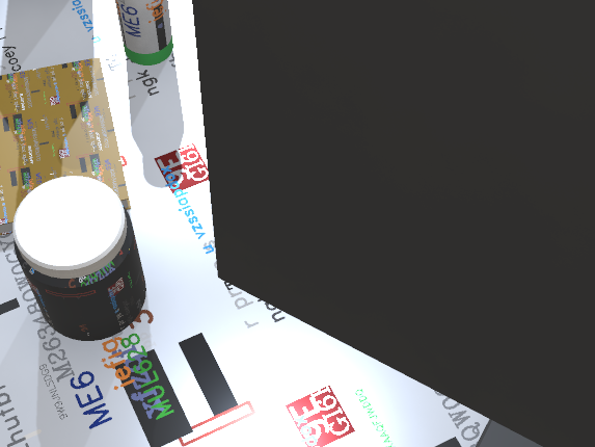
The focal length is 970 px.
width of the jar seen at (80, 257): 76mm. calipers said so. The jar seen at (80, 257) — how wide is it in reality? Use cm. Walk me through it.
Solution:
Actual size = 7.6 cm (your figure)
So the width is 7.6 cm.
